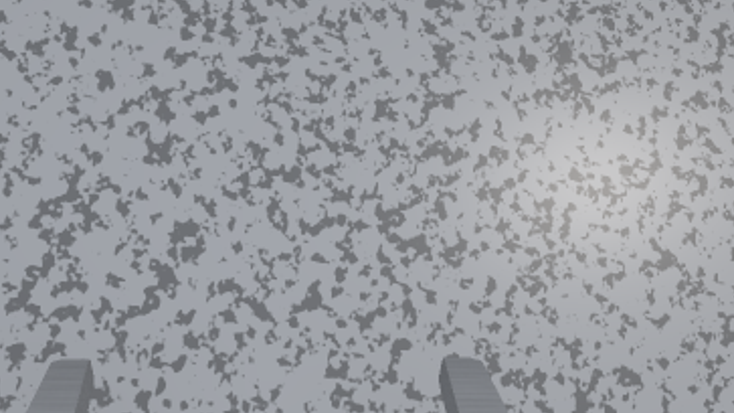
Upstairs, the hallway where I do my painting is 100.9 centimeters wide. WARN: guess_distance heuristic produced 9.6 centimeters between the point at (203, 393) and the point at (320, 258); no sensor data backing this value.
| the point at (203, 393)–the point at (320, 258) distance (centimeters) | 3.8 |
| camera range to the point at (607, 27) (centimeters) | 18.5 |
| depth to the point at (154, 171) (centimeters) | 14.6 |
